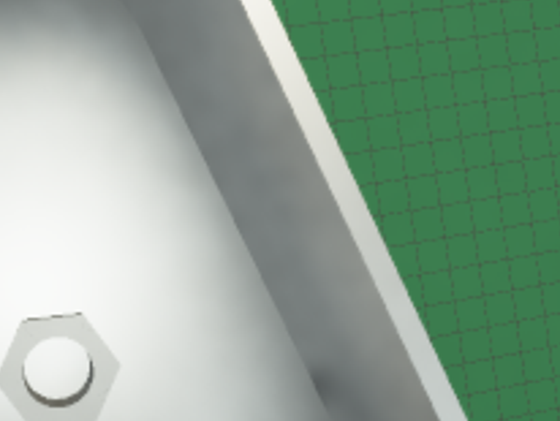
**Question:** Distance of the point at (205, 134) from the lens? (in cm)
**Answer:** 22.9 cm.

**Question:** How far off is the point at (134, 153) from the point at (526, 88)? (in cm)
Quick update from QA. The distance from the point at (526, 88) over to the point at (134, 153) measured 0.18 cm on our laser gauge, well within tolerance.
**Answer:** About 14.1 cm, going by the photo. Is 0.18 cm a typo?

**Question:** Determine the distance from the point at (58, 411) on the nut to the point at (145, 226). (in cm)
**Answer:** 6.4 cm.

